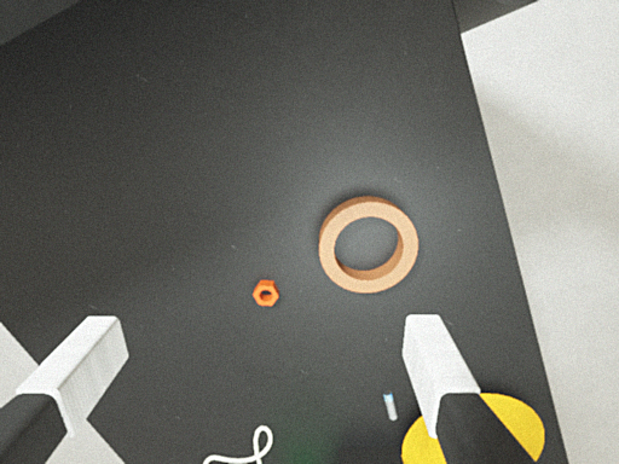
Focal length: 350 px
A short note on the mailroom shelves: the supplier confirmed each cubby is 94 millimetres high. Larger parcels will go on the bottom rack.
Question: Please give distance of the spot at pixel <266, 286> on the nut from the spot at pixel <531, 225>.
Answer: 1009 millimetres.

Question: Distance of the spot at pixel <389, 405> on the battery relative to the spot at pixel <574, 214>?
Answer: 972 millimetres.

